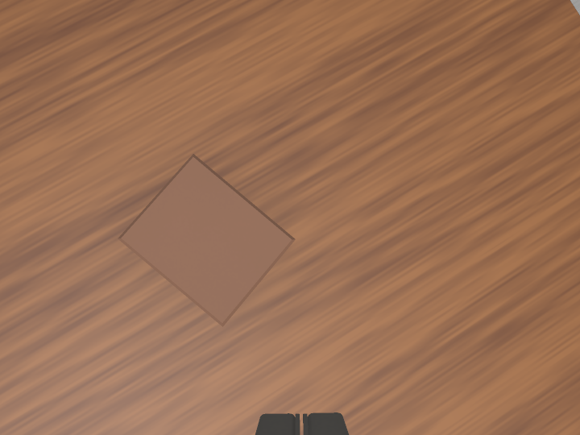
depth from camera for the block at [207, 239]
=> ~14.9 cm
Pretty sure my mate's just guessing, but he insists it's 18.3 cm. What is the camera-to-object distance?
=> ~14.9 cm
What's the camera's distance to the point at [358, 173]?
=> ~17.6 cm
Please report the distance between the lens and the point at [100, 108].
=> ~17.1 cm
